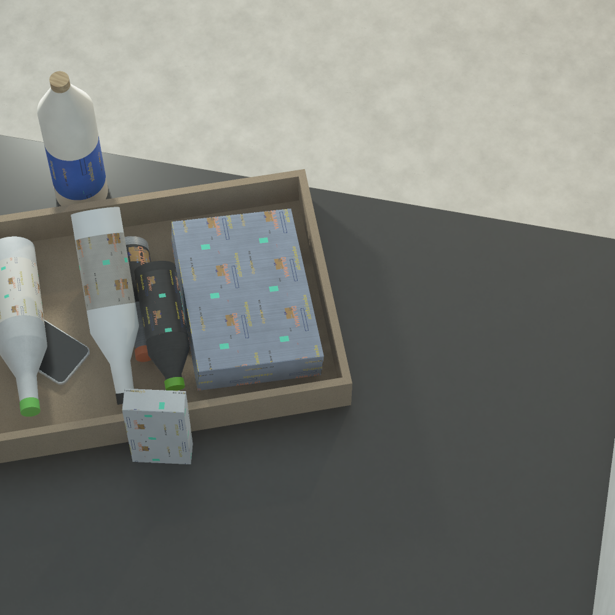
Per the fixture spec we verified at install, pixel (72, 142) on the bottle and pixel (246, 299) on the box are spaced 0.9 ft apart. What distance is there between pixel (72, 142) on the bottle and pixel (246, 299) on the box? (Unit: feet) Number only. 0.9
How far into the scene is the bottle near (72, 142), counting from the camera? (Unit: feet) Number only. 6.7
